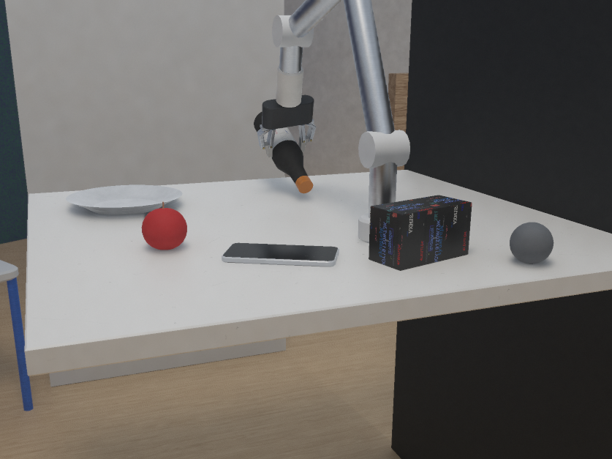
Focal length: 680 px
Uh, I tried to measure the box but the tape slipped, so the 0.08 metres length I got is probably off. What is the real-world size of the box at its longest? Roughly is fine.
0.15 metres
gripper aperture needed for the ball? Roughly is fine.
0.05 metres
